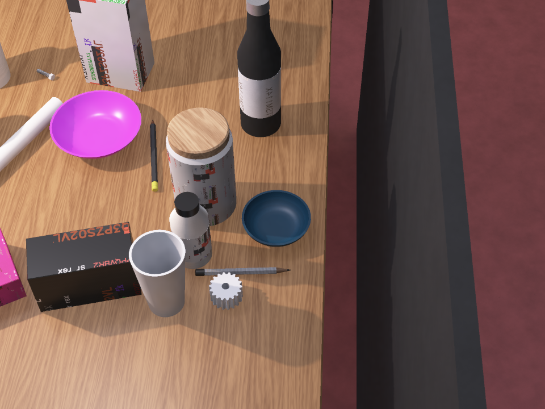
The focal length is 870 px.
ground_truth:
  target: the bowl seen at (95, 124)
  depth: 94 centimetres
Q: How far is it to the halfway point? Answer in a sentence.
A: Going by the figure you gave, it's 47 centimetres.
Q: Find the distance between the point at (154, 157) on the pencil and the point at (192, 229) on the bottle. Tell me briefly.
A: 15.3 centimetres
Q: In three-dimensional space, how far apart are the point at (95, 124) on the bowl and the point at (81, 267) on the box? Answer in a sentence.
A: It comes to 22.8 centimetres.
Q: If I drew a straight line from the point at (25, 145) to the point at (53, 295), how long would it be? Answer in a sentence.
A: It comes to 20.6 centimetres.
